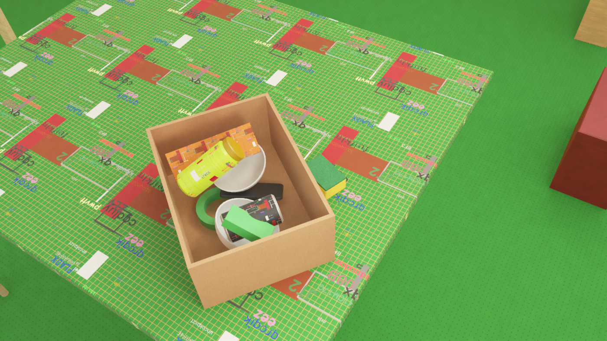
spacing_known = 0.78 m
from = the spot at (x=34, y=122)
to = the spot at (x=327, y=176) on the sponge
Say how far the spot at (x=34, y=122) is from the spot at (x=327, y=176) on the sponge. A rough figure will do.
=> I get 0.78 m.
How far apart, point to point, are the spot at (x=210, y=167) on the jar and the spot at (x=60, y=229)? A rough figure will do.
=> I get 0.4 m.
